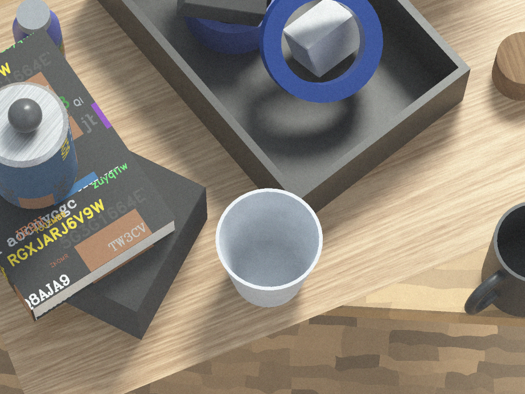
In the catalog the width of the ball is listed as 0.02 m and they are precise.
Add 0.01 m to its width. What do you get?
That comes to 0.03 m.
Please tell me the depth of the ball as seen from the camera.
That's 1.26 m.
